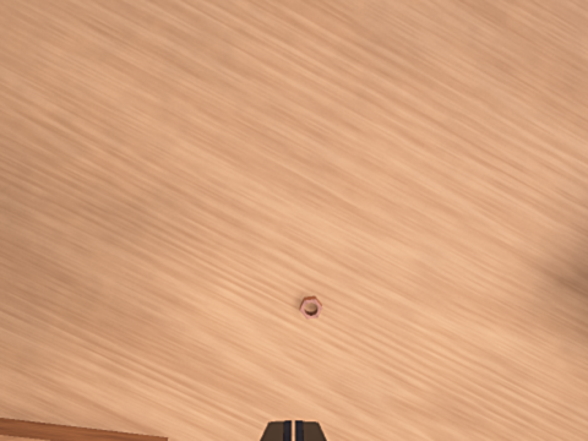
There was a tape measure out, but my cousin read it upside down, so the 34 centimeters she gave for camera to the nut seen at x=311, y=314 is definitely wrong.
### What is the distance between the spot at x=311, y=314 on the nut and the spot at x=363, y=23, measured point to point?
Estimated: 14 centimeters.

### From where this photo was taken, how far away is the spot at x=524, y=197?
Around 24 centimeters.

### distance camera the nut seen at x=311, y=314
Roughly 25 centimeters from the viewpoint.

